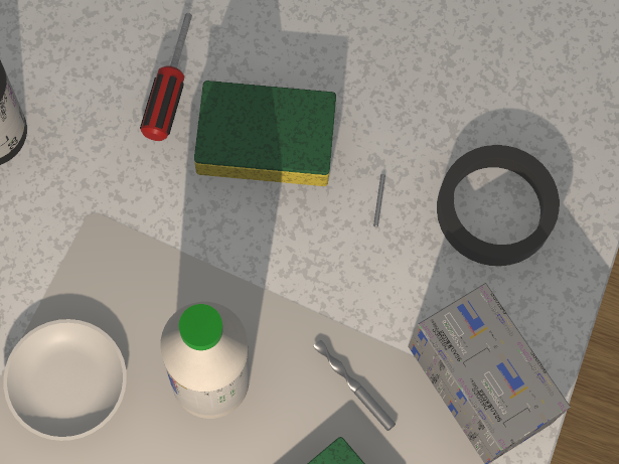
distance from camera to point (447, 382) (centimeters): 111.4
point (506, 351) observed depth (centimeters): 109.6
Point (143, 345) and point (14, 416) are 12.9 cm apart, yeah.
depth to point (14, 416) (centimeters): 123.6
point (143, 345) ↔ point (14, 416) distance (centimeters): 12.9
